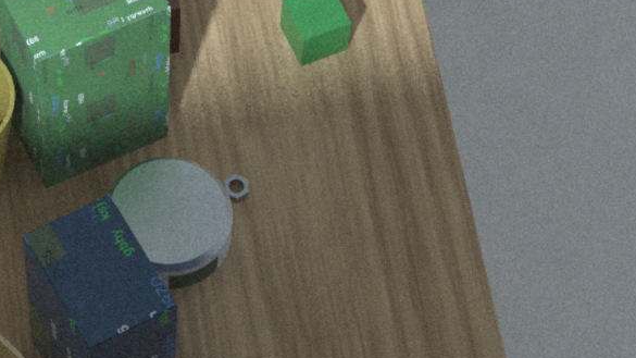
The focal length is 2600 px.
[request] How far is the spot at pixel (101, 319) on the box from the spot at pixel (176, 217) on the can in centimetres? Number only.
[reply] 18
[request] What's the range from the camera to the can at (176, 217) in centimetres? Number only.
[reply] 170
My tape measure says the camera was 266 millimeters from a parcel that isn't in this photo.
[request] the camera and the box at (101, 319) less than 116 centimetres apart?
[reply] Nope.
